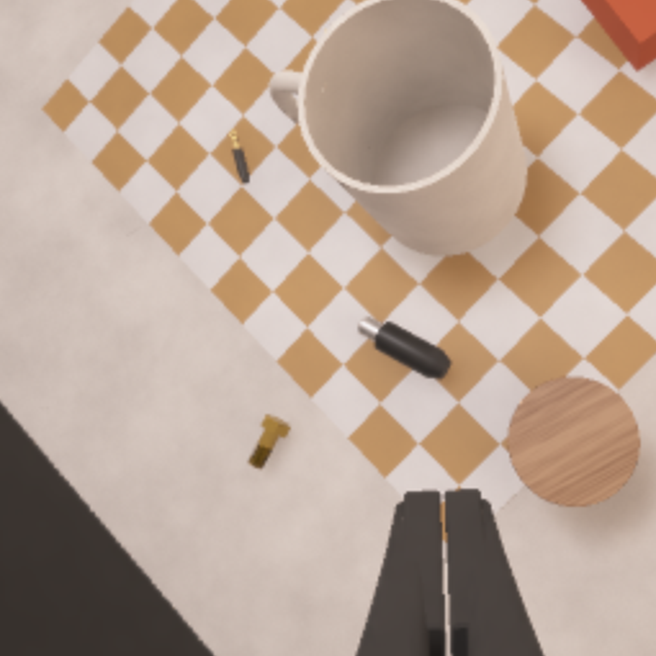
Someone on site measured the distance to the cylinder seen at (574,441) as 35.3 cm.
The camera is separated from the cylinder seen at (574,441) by 35.3 cm.
